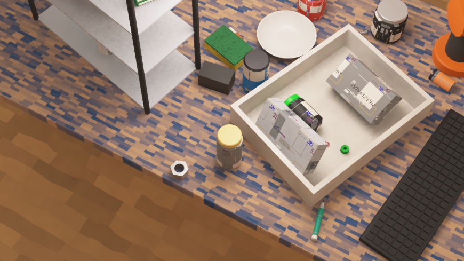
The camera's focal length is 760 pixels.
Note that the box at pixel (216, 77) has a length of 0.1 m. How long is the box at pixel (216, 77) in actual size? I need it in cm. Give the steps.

Physical size: about 10.0 cm (from the question)
No estimate is needed, so the answer is 10.0 cm.
